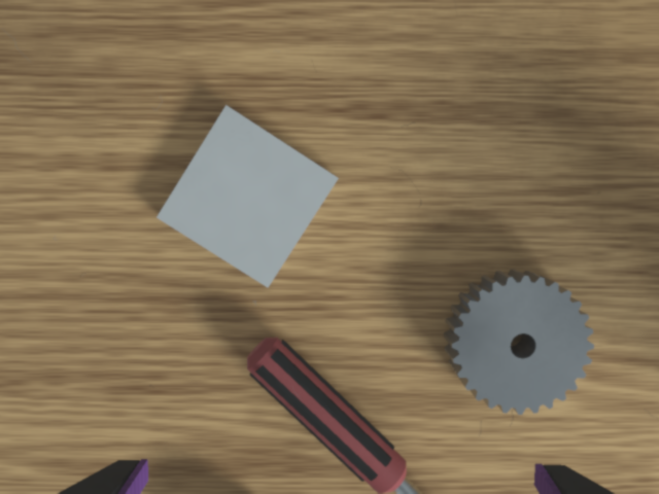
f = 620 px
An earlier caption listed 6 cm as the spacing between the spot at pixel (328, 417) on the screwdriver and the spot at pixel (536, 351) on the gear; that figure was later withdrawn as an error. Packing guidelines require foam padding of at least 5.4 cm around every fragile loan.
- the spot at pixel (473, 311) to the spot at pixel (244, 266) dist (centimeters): 8
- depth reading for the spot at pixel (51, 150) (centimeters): 23
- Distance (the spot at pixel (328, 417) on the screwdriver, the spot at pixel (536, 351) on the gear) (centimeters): 8
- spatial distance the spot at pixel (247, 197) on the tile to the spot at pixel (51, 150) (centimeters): 8
